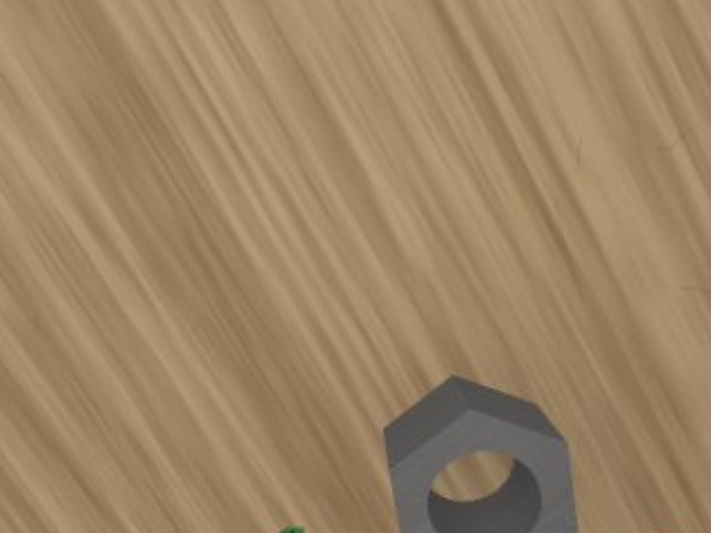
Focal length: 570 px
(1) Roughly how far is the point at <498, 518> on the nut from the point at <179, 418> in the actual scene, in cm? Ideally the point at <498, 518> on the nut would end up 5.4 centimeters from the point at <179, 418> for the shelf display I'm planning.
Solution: 8.2
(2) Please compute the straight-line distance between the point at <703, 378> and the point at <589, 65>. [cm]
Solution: 8
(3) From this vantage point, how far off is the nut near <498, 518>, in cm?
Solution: 13.8
